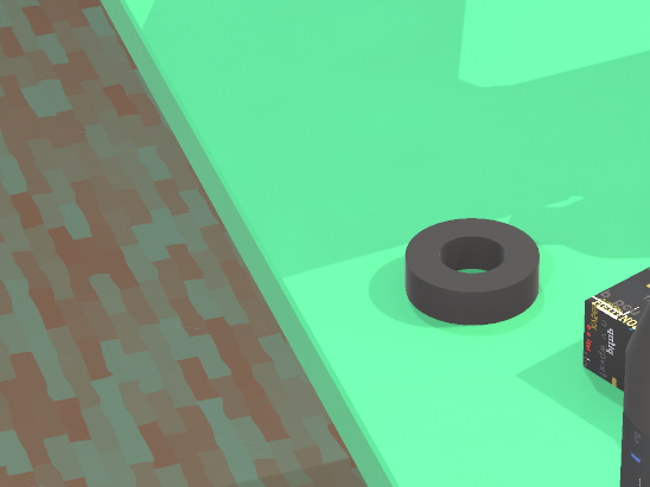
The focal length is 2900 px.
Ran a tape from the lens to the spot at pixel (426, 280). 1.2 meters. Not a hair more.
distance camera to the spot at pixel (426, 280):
1.2 meters
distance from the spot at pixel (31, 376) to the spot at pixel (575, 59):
1.1 meters
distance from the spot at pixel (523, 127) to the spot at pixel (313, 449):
1 meter
